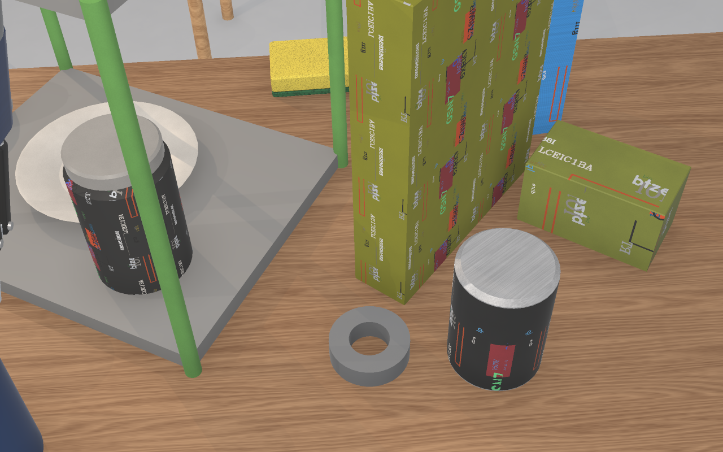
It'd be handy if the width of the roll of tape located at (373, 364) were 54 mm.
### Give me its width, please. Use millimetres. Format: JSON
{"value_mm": 62}

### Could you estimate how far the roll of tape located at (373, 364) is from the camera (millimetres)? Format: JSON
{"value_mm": 675}

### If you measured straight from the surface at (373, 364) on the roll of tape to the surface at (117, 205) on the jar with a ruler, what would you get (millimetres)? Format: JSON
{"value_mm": 224}

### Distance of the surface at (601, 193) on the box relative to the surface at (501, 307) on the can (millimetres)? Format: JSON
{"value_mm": 182}

